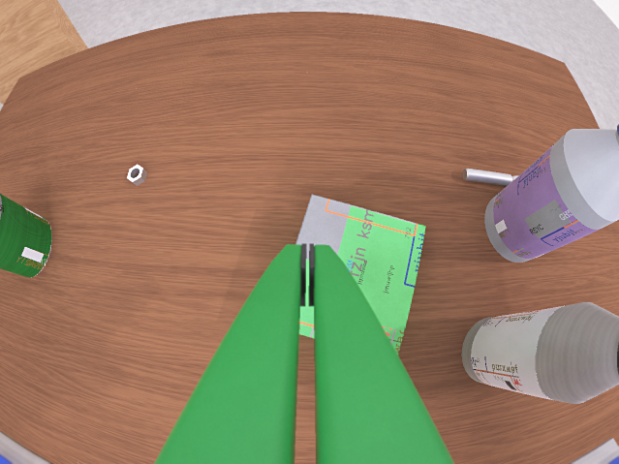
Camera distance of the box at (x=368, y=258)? approx. 18.2 centimetres
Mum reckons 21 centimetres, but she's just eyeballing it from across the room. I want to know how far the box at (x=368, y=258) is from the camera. approx. 18.2 centimetres
